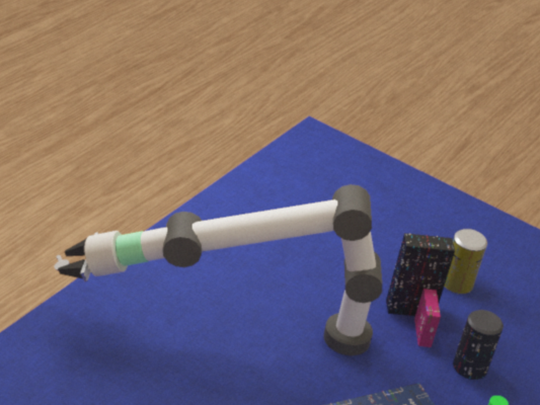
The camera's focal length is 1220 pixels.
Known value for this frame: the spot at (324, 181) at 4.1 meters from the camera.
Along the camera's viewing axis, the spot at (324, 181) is 4.1 meters out.
